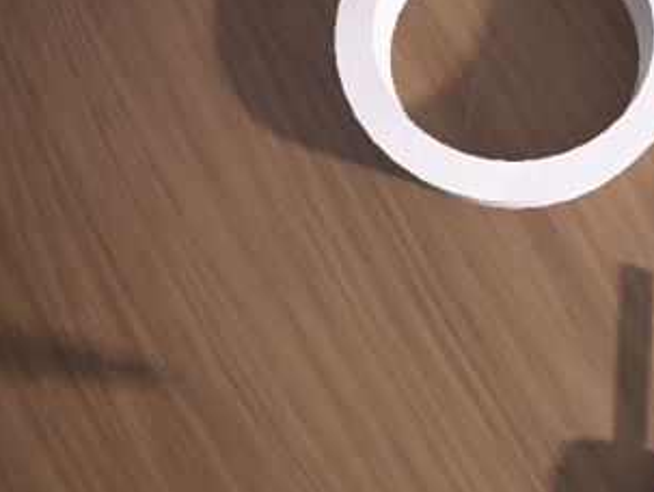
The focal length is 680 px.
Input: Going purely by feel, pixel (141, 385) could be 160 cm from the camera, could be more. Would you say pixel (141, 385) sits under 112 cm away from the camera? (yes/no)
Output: yes
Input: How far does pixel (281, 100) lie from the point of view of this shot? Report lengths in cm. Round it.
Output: 21 cm
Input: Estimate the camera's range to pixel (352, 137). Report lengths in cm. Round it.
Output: 21 cm
